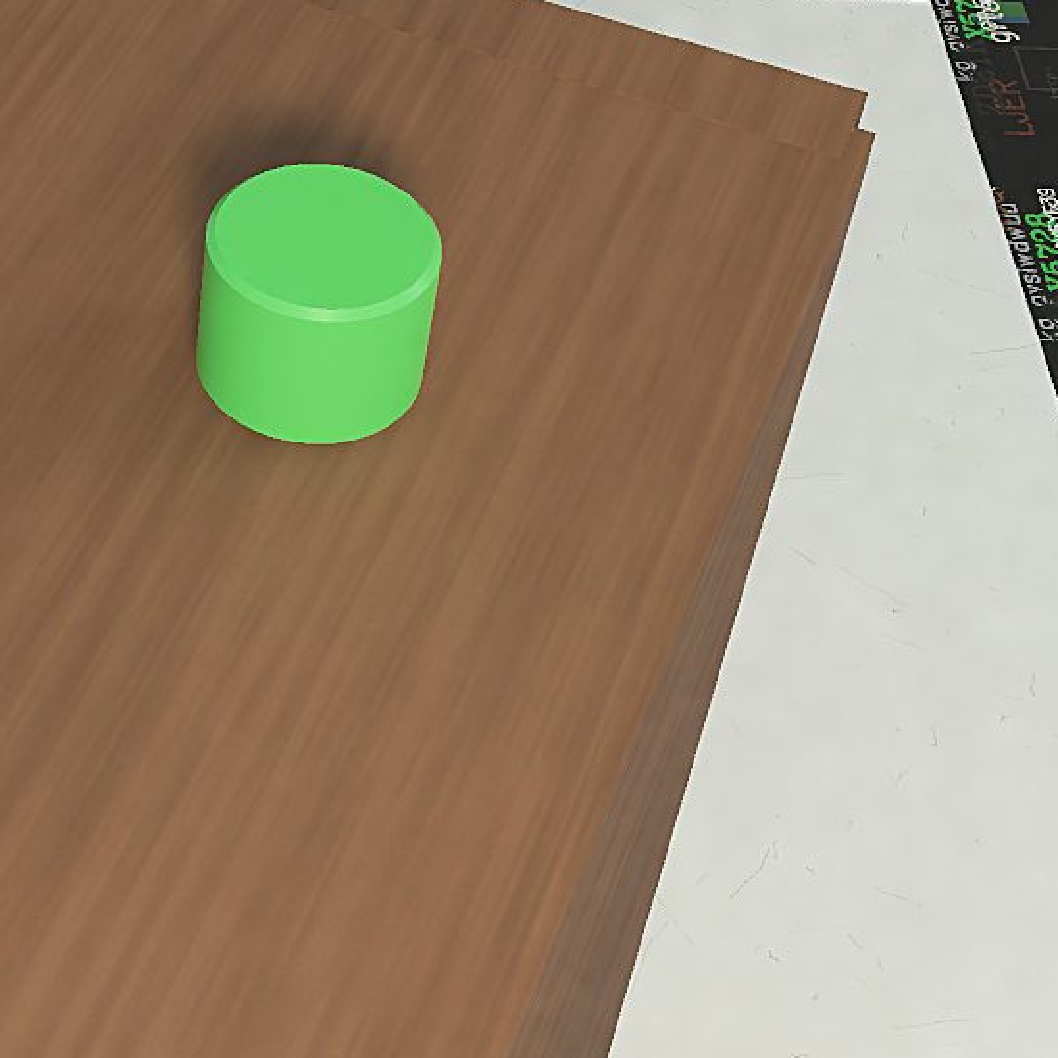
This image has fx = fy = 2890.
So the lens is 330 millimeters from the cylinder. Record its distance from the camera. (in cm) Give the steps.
Distance = 33.0 cm (from the question)
So the depth is 33.0 cm.
